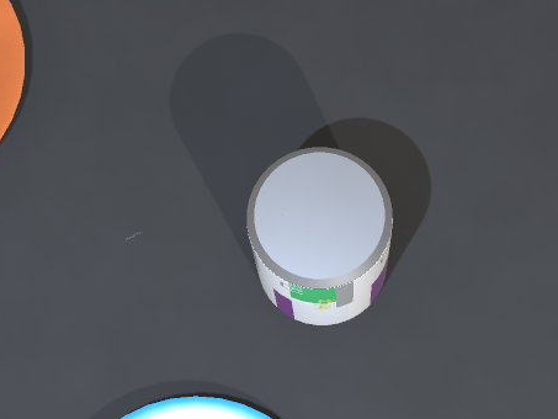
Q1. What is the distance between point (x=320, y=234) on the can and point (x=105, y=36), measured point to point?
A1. I get 22.8cm.

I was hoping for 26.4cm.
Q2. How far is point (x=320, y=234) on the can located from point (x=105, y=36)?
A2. 22.8cm or so.

